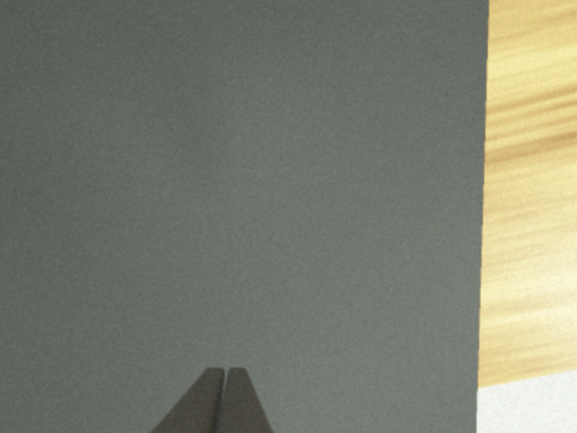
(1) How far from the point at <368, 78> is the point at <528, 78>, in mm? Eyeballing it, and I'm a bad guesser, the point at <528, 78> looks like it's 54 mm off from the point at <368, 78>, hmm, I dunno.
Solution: 116 mm
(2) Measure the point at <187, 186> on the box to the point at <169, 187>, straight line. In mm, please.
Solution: 7 mm
